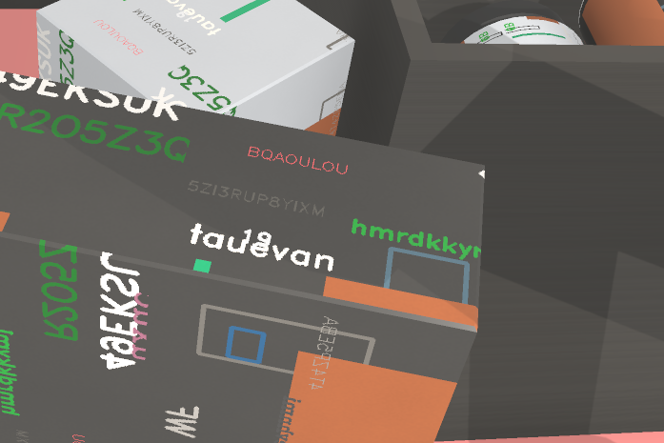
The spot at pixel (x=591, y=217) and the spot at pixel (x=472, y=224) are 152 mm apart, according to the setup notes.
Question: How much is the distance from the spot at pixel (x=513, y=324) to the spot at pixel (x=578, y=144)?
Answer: 84 mm

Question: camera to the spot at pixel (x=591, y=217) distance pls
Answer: 357 mm

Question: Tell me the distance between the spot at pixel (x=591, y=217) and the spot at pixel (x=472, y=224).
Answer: 152 mm

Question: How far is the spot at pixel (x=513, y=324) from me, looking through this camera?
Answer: 392 mm

